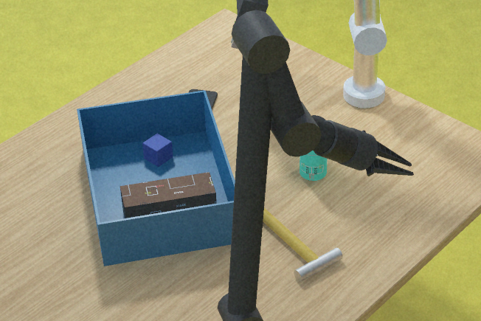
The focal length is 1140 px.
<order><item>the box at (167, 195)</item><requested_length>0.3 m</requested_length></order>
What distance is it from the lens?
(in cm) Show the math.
Actual span ~ 20.1 cm
Endpoints: (121, 202), (214, 187)
Span in pixels = sqrt((214 - 121)**2 + (202 - 187)**2) = 94 px
Distance = focal length * actual span / span in pixels = 1140 * 20.1 / 94 = 243.8 cm
